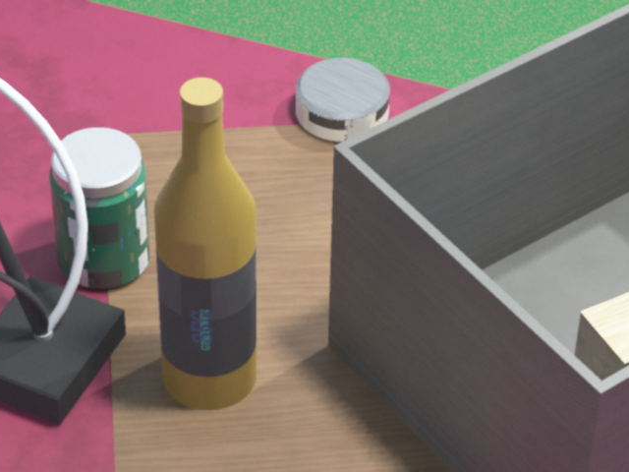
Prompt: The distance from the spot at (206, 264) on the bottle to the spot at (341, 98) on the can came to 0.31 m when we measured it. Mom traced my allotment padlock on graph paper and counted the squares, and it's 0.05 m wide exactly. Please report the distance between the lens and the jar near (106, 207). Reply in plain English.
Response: The distance from the camera to the jar near (106, 207) is 1.41 m.

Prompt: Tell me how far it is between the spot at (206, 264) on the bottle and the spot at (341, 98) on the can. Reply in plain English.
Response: Measured point to point, the spot at (206, 264) on the bottle and the spot at (341, 98) on the can are 0.31 m apart.

